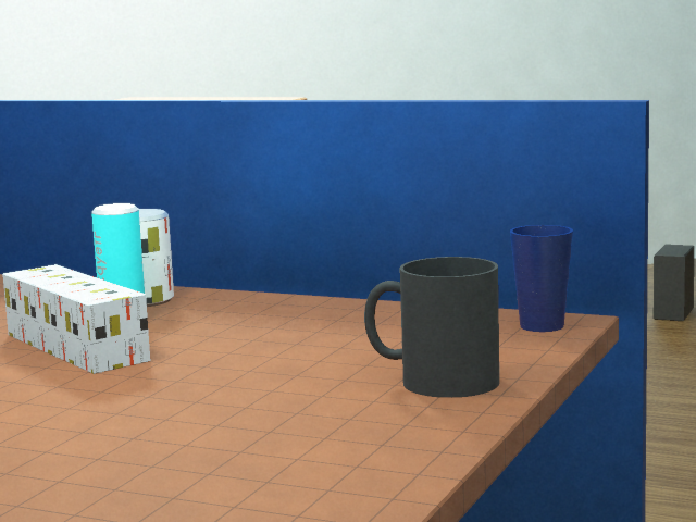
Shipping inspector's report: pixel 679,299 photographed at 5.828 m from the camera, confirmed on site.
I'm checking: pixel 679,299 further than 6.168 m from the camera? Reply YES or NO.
NO
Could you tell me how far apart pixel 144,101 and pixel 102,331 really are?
0.705 m
